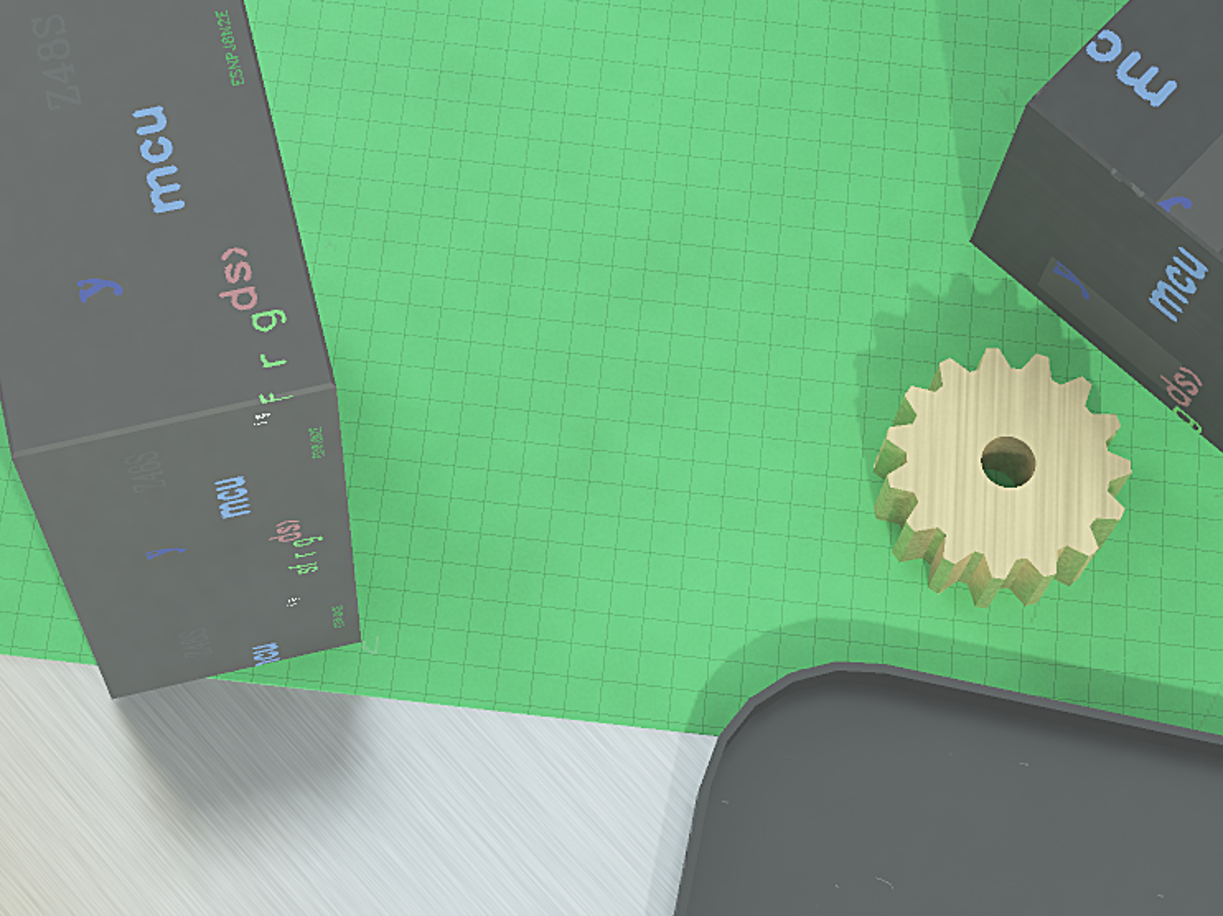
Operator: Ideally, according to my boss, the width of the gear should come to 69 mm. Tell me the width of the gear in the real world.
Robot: approximately 57 mm
